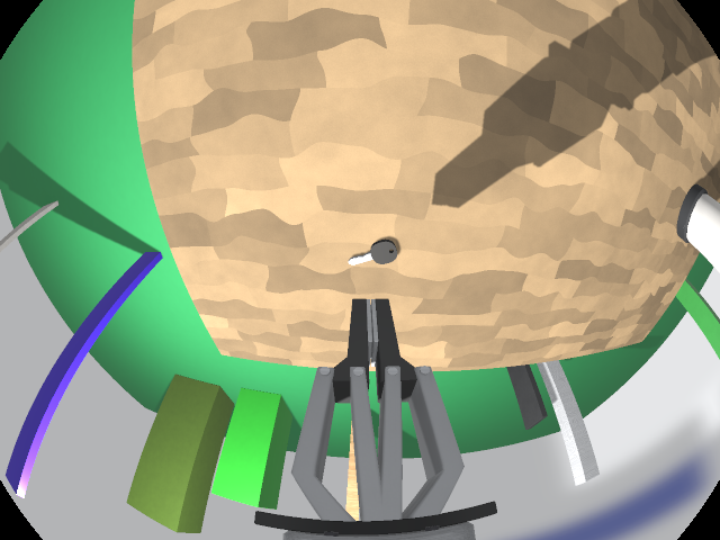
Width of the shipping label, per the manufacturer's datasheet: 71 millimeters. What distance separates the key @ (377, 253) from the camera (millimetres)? 214
